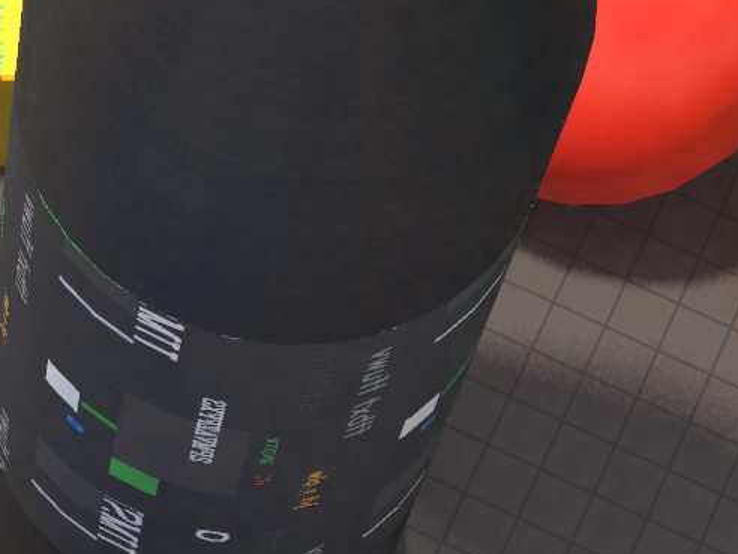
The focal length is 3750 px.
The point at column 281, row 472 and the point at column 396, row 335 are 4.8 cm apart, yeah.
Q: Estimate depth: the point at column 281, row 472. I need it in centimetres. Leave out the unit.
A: 57.5
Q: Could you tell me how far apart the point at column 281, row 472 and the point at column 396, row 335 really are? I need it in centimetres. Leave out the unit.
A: 4.8
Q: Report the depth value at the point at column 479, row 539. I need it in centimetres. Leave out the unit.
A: 68.8
